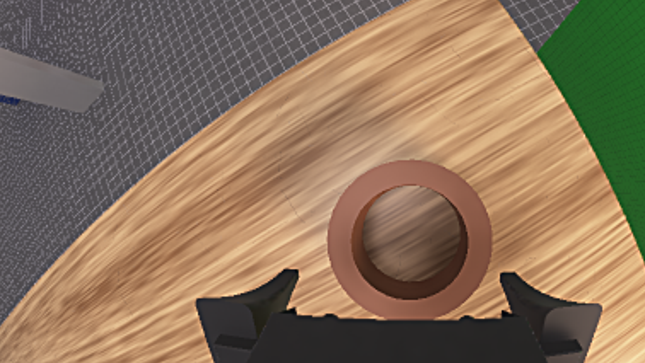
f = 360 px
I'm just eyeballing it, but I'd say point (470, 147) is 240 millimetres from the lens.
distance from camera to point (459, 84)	260 millimetres
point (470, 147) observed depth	258 millimetres
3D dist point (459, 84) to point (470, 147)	51 millimetres
